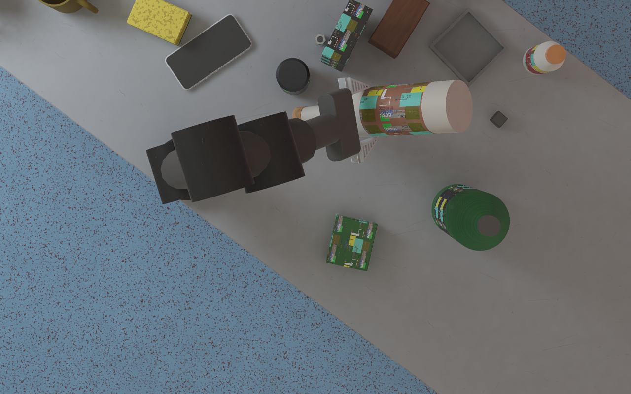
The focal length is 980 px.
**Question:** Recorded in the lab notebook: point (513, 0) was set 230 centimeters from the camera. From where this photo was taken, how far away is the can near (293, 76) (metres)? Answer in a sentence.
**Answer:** That's 1.52 m.

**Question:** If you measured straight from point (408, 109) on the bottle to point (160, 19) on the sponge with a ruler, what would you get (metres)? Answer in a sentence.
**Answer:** It comes to 0.47 m.

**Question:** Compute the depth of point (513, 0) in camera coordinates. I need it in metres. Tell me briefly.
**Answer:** Using the given value, 2.3 m.

